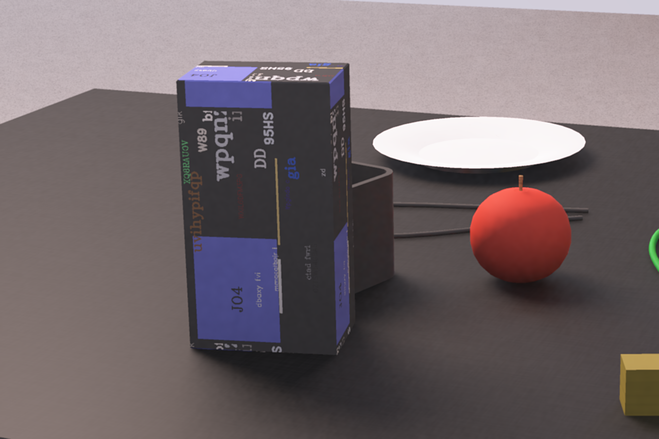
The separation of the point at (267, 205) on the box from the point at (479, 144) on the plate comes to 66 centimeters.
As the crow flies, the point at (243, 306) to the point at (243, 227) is 6 centimeters.
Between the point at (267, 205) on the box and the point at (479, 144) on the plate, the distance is 66 centimeters.
